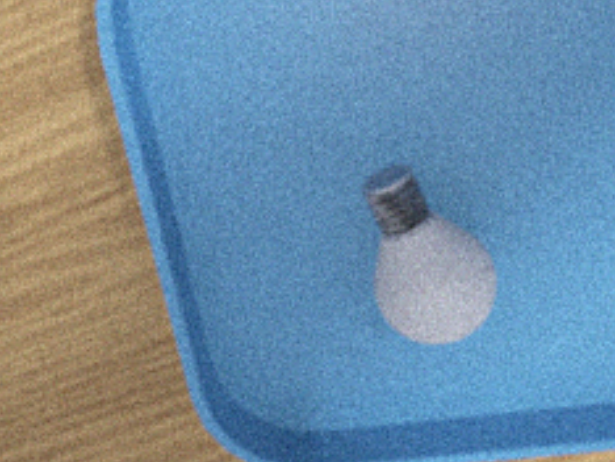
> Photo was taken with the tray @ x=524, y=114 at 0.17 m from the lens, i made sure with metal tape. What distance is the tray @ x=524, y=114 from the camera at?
0.17 m
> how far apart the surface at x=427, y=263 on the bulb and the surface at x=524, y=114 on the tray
0.035 m
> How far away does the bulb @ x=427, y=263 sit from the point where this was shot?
0.163 m
